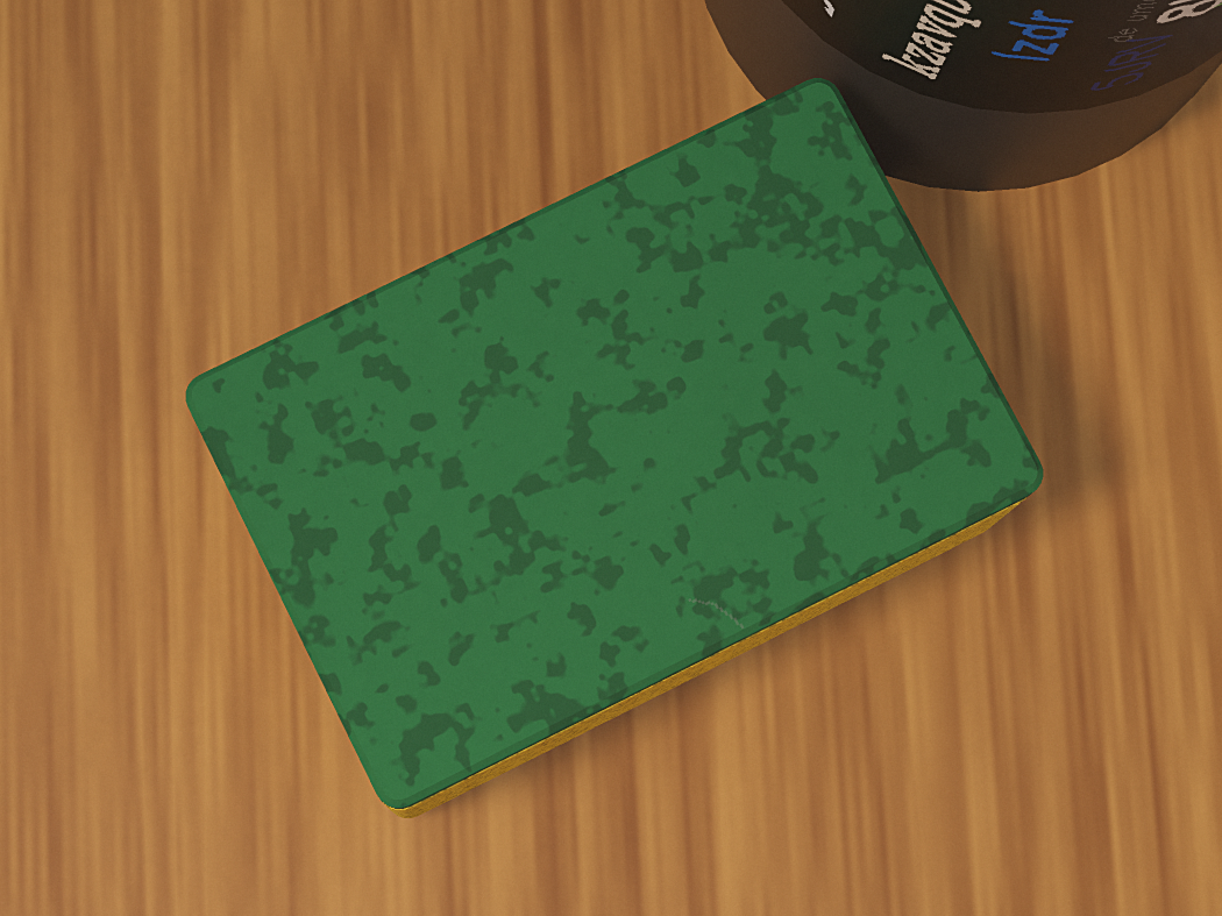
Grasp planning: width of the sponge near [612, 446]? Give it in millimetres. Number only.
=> 67
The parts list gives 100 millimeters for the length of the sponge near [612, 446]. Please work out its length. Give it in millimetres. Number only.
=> 100
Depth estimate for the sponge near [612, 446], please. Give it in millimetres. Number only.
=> 359
